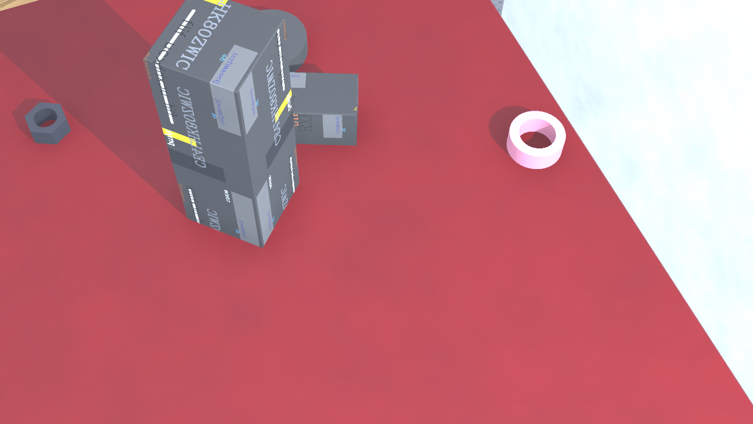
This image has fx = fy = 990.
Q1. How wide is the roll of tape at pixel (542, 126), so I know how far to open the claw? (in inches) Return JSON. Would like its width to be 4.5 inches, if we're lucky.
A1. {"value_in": 1.9}

